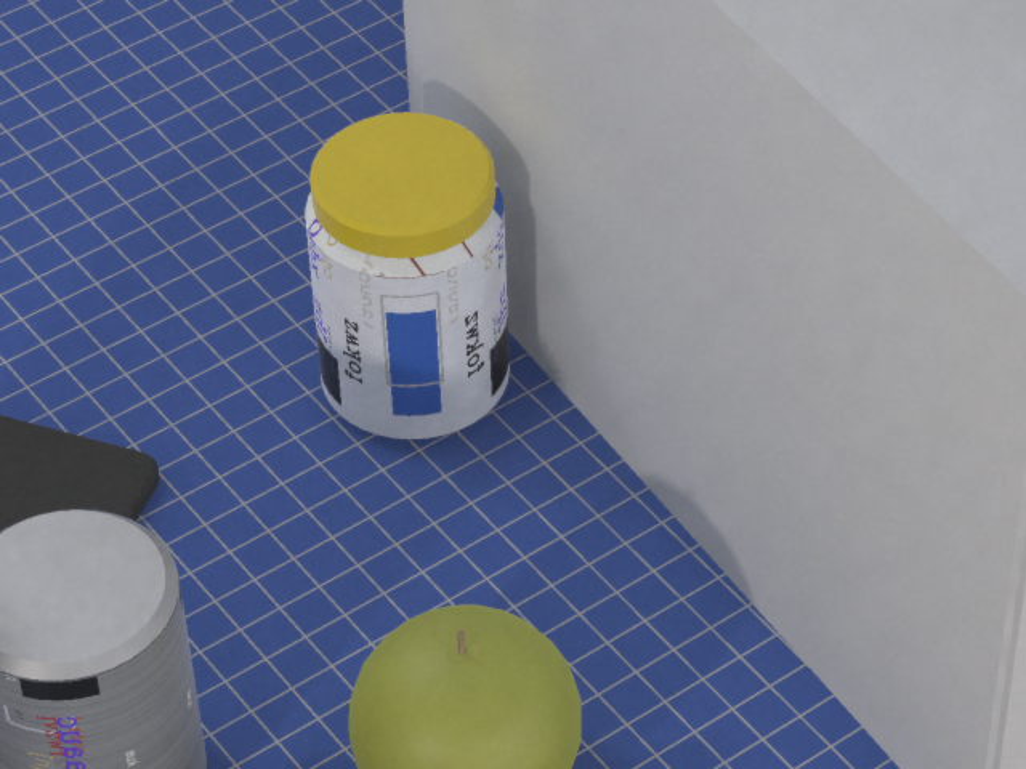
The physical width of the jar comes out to 0.073 metres.
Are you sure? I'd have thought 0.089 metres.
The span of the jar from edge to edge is 0.073 metres.
